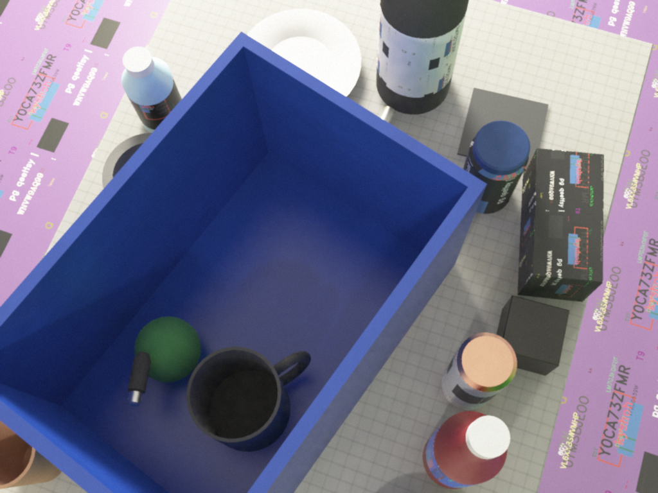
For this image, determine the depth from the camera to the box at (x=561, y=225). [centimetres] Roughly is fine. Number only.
79

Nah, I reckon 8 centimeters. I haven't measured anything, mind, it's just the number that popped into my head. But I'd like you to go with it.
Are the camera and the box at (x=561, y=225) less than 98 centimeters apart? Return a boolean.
True

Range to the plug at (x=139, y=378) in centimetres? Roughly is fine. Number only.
74

